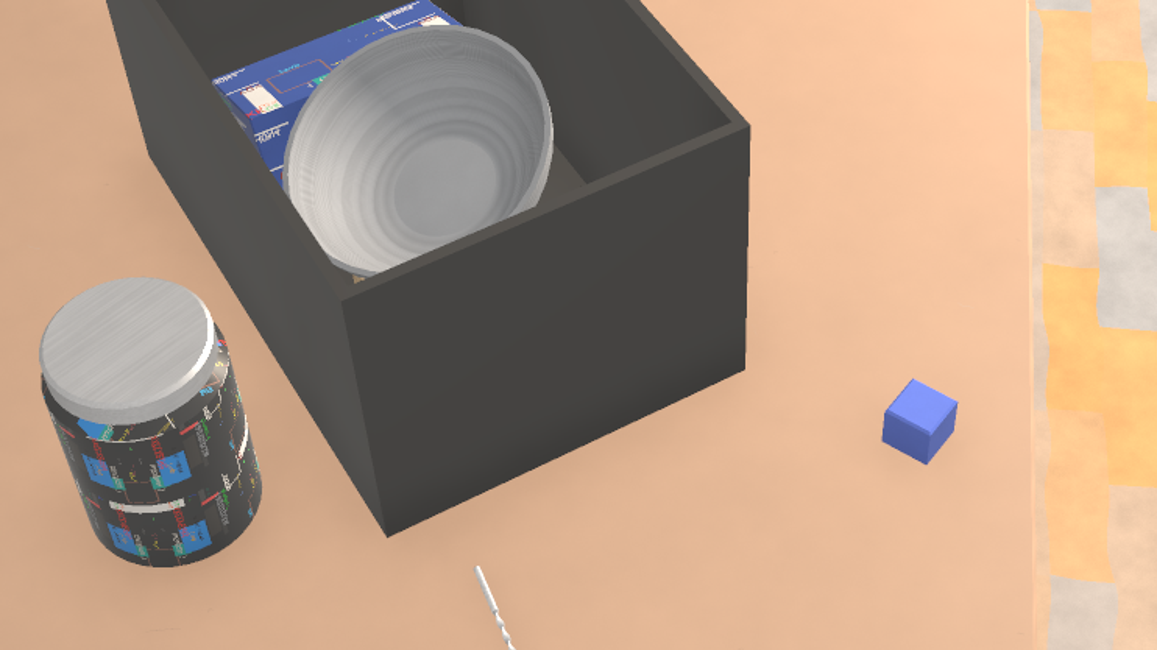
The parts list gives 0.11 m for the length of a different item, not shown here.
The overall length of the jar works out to 0.138 m.
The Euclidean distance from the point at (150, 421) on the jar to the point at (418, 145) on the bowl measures 0.225 m.
